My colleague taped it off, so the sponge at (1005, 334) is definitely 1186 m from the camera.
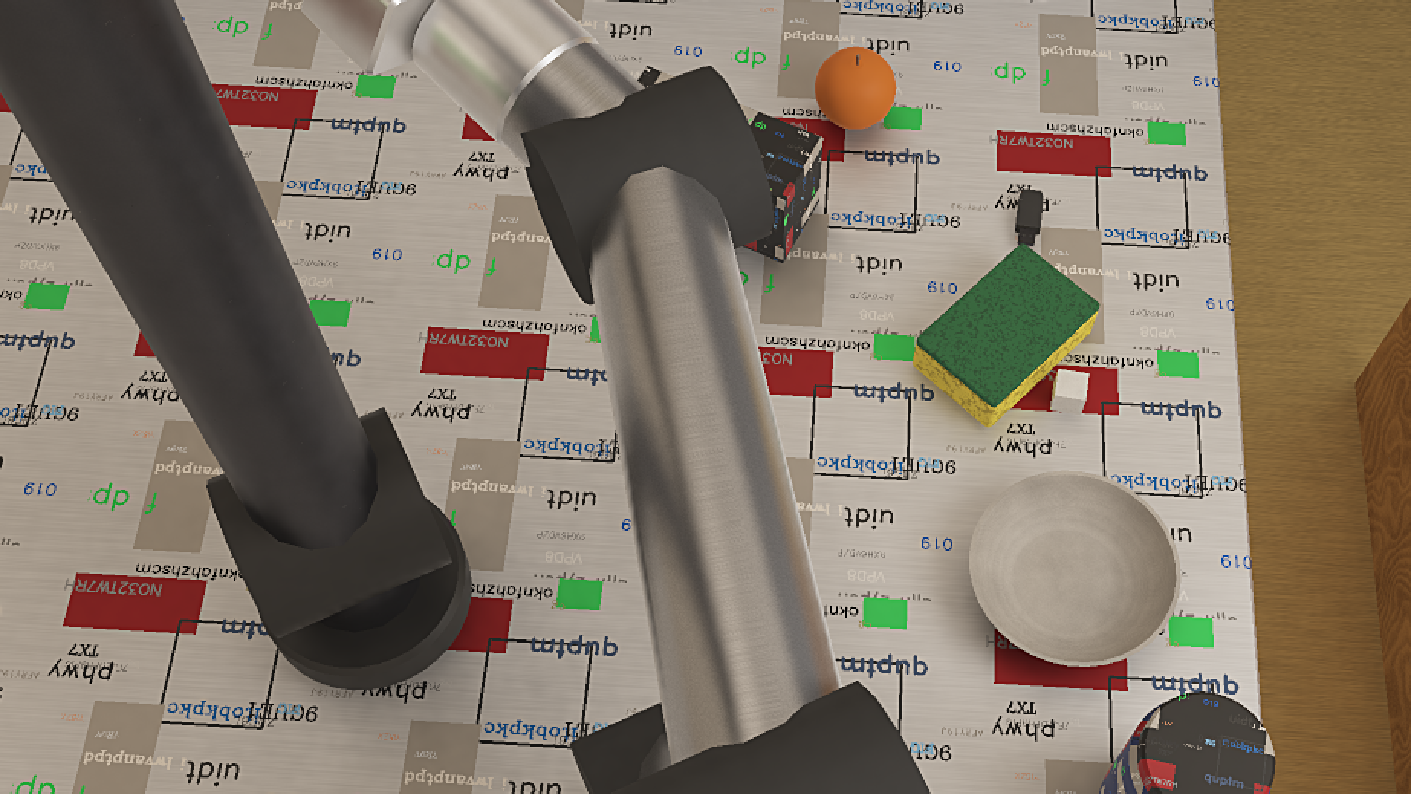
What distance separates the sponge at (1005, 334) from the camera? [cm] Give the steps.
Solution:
1186 m can't be right, so I'll go by the picture.
Real size ≈ 8.0 cm
Edge pixels: (966, 292), (1045, 375)
Apparent size = √((1045 - 966)² + (375 - 292)²) = 115 px
Focal length ≈ 1730 px
Distance from the camera = focal length × real size / apparent size = 1730 × 8.0 / 115 = 120.3 cm
